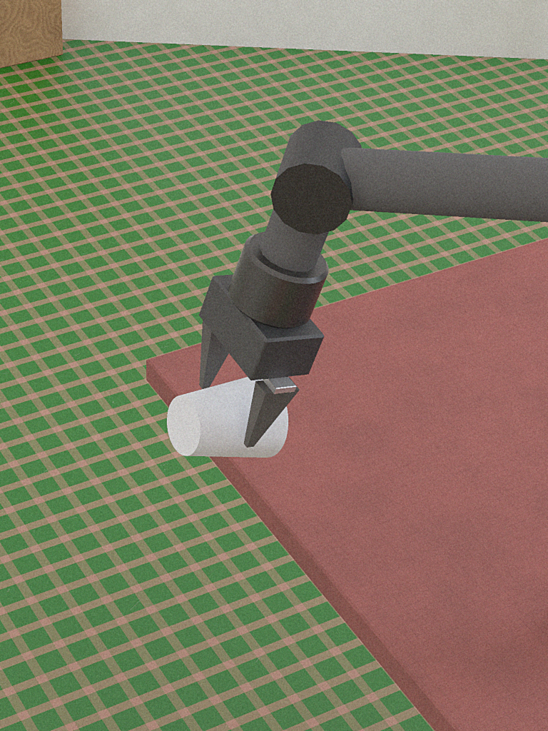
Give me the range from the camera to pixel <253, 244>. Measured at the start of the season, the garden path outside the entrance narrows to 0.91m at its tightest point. I'd say 1.29m.
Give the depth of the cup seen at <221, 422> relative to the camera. Looks like 1.35m.
